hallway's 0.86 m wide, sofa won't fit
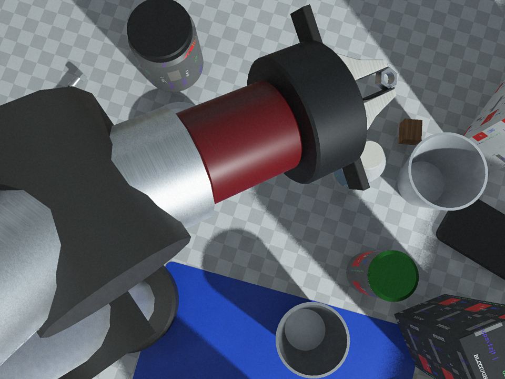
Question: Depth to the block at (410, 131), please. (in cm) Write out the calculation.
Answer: Physical size ≈ 2.7 cm
Endpoints: (399, 131), (421, 132)
Apparent size = sqrt((421 - 399)^2 + (132 - 131)^2) = 22 px
Focal length ≈ 520 px
Depth = focal length * physical size / apparent size = 520 * 2.7 / 22 = 63.8 cm
